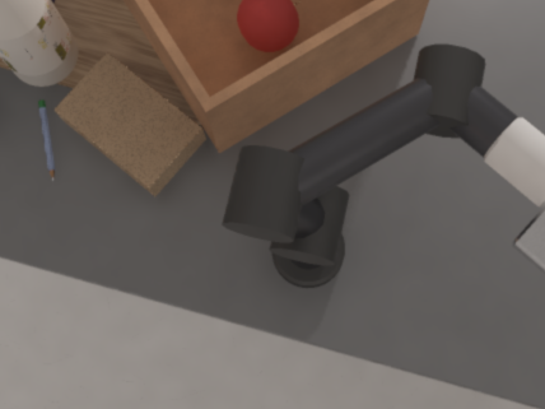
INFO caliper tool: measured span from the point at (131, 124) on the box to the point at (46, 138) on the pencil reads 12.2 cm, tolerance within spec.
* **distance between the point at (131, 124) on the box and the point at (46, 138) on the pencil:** 12.2 cm
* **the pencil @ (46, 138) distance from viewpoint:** 113.8 cm
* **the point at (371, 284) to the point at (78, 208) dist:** 37.1 cm
